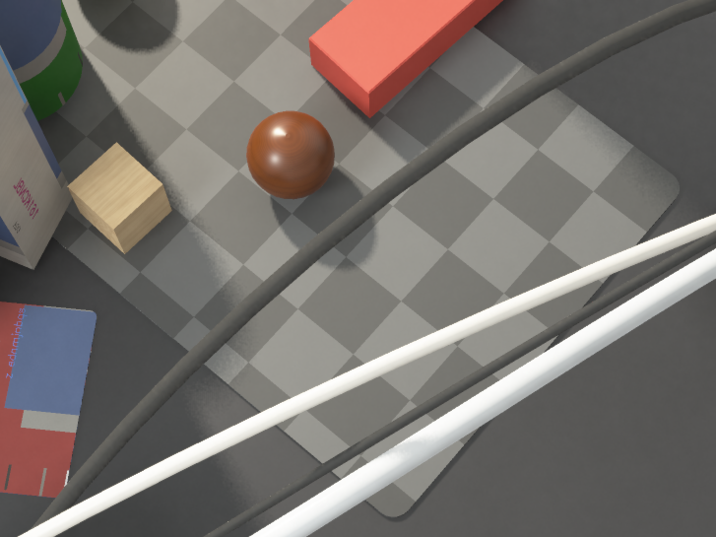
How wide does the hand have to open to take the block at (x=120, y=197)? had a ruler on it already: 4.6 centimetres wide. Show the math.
Real size = 4.6 cm, as given
So the width is 4.6 cm.
